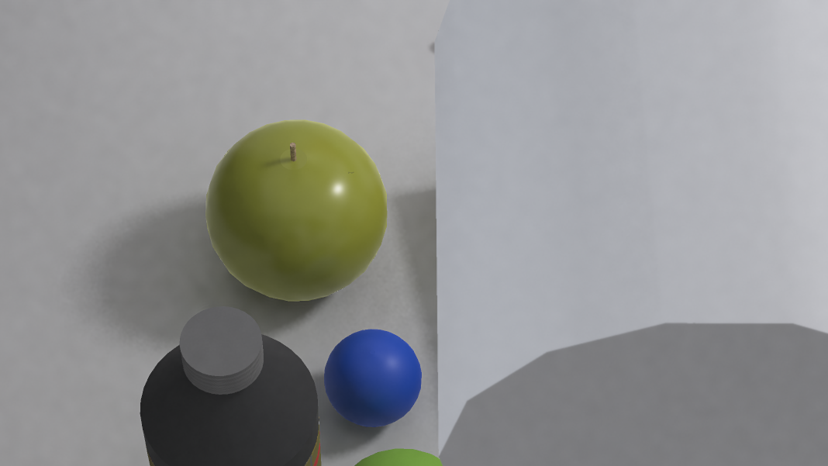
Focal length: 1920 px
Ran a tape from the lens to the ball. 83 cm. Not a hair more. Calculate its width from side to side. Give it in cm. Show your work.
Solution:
Depth ≈ 83.0 cm (as stated)
Edges: (324, 377), (421, 377)
Size in the image = 421 - 324 = 97 px
Physical size = depth · size in the image / focal length = 83.0 · 97 / 1920 = 4.2 cm
